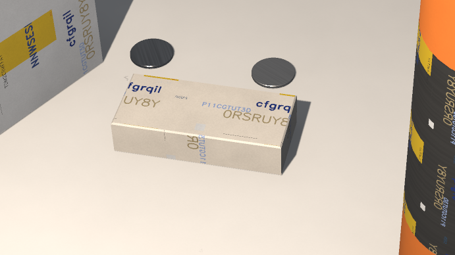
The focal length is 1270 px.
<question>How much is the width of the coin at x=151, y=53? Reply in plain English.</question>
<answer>Looks like 2.5 centimetres.</answer>
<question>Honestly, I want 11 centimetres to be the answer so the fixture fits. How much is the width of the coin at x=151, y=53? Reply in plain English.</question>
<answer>Around 2.5 centimetres across.</answer>
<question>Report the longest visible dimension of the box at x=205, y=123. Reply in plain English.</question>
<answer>My estimate is 9.4 centimetres.</answer>
